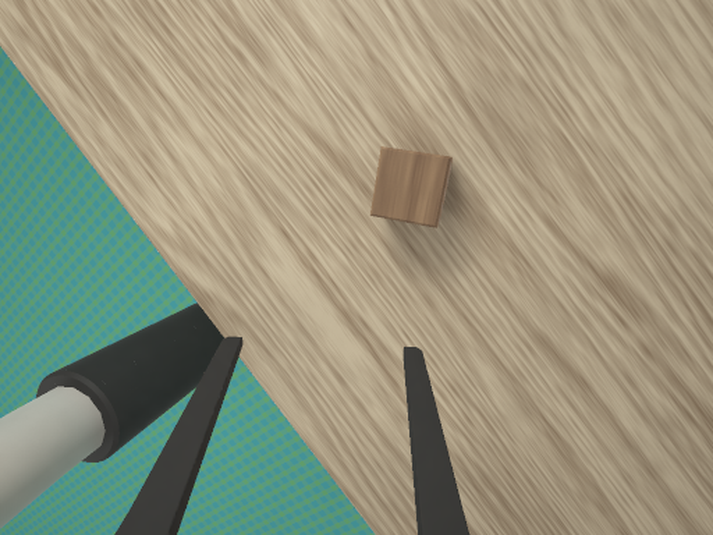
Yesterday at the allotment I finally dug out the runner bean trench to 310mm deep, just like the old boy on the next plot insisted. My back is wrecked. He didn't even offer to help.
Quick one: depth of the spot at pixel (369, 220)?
The spot at pixel (369, 220) sits about 258mm away.

